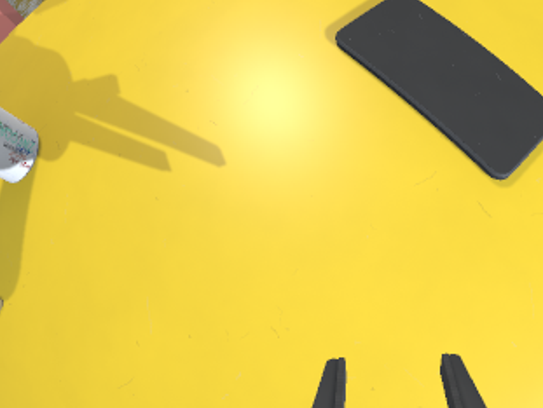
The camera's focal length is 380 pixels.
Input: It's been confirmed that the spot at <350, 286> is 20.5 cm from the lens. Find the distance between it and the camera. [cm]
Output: 20.5 cm.
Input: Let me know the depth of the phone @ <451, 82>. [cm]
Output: ~21.5 cm.
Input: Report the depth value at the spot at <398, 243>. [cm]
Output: ~20.4 cm.
